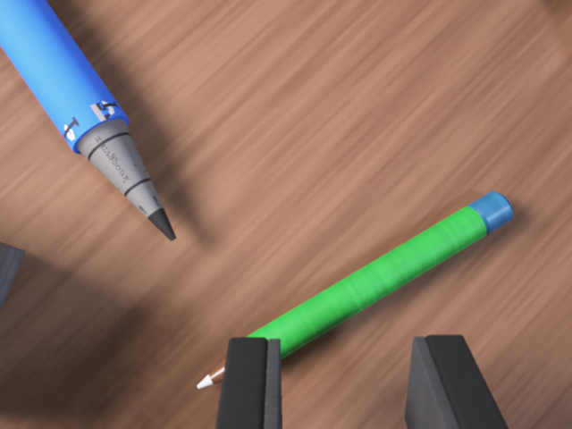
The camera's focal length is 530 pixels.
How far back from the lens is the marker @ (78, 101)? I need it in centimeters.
11.5 cm
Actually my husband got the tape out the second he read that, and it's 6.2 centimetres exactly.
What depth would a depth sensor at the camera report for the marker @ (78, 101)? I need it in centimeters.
6.2 cm
